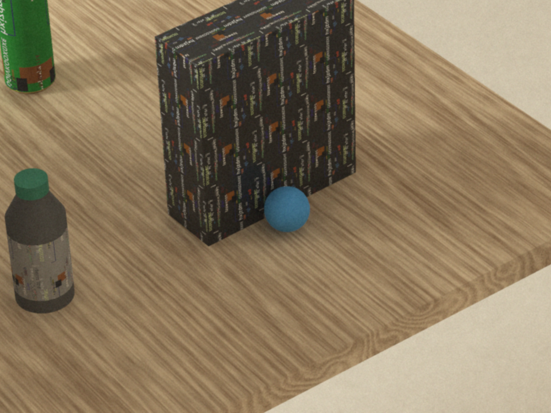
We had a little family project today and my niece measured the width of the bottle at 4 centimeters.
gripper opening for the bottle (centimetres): 4
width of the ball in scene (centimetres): 3
